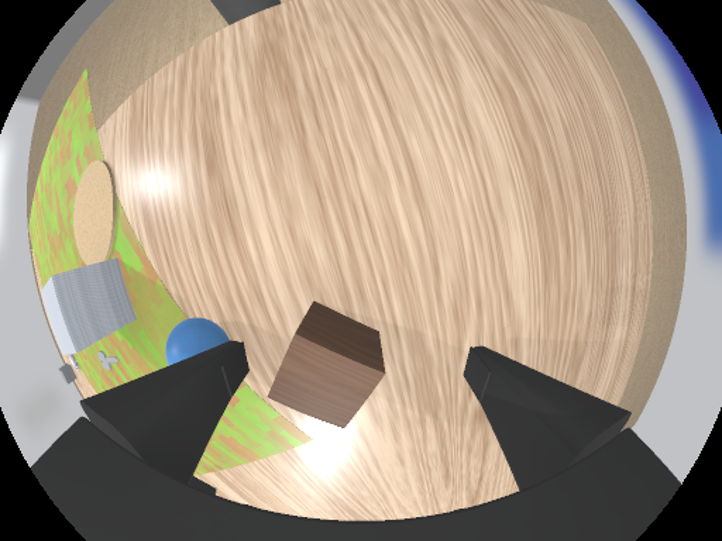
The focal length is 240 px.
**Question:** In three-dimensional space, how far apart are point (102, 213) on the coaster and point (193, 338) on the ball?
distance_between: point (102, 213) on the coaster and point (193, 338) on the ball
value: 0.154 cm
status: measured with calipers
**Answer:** It looks closer to 0.154 m, so I'd double-check that 0.154 cm.

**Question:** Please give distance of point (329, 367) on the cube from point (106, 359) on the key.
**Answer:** Roughly 0.281 m in a straight line.

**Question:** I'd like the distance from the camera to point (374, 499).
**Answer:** The camera is 0.177 m from point (374, 499).

